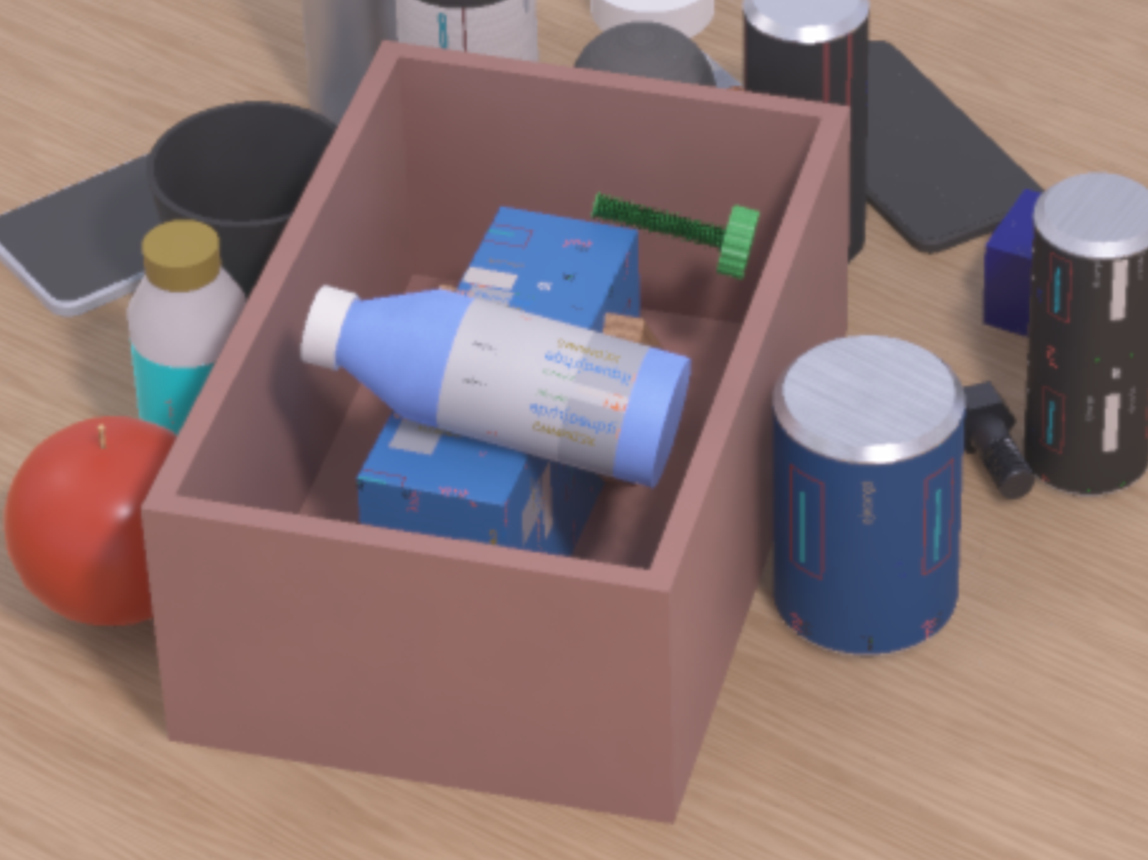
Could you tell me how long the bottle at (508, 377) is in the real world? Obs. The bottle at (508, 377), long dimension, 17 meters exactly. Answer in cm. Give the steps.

17 meters can't be right, so I'll go by the picture.
Depth ≈ 171.9 cm
Edge pixels: (309, 321), (676, 424)
Span in the image = √((676 − 309)² + (424 − 321)²) = 381 px
Focal length ≈ 4550 px
Real span = depth × span in the image / focal length = 171.9 × 381 / 4550 = 14.4 cm
